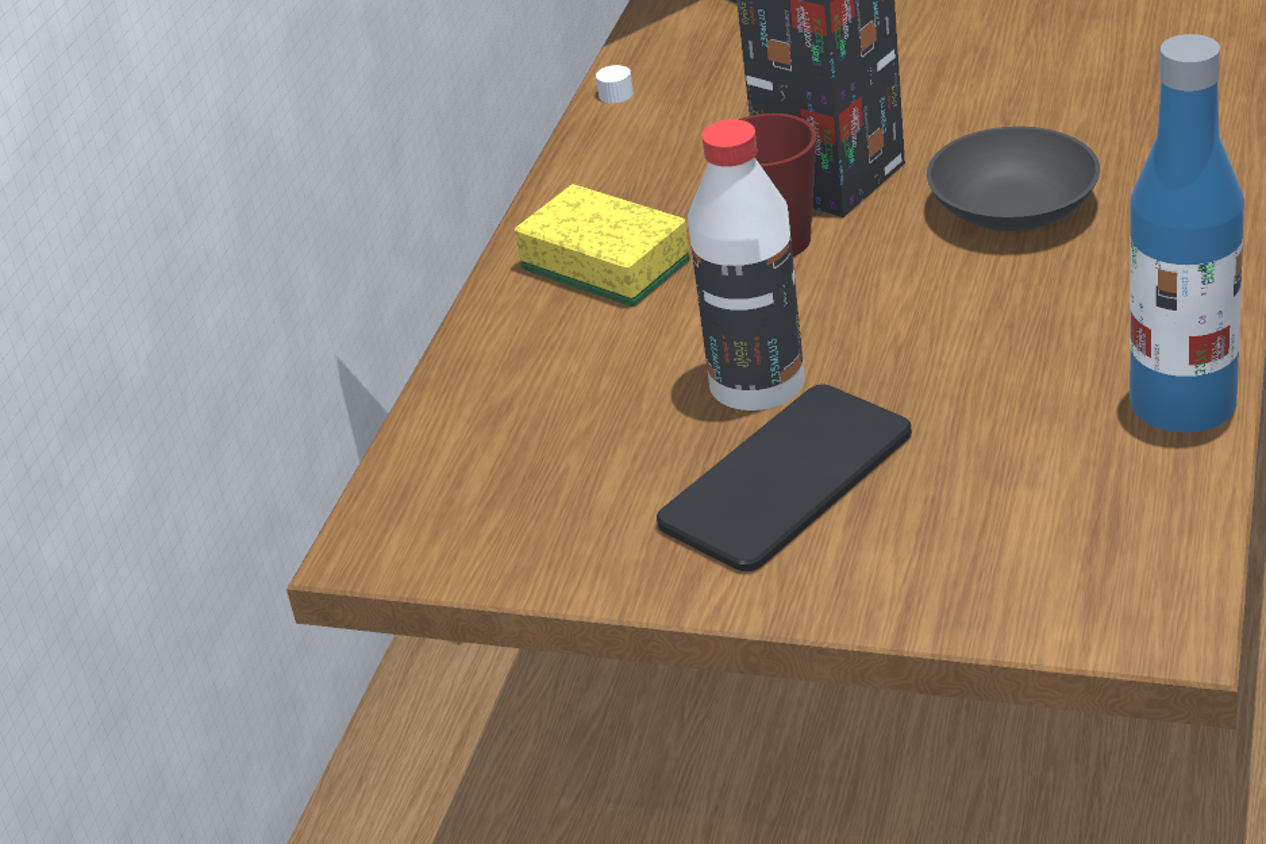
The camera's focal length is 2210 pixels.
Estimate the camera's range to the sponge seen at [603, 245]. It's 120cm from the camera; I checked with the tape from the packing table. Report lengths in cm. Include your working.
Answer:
Depth ≈ 120.0 cm (from the question)
So the depth is 120.0 cm.
